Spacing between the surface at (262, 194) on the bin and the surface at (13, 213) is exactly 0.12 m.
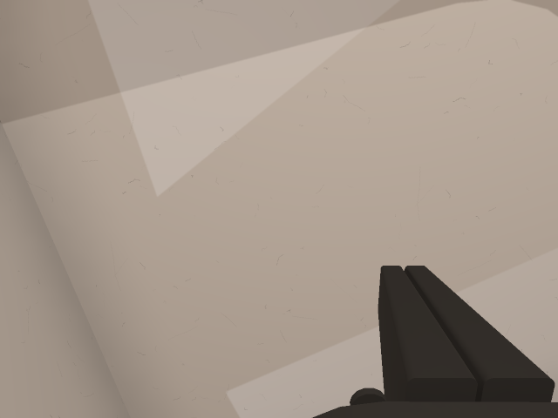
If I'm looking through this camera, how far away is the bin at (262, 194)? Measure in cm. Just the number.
26.6
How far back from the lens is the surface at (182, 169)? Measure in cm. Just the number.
26.1
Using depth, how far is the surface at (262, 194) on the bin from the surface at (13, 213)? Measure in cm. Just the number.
12
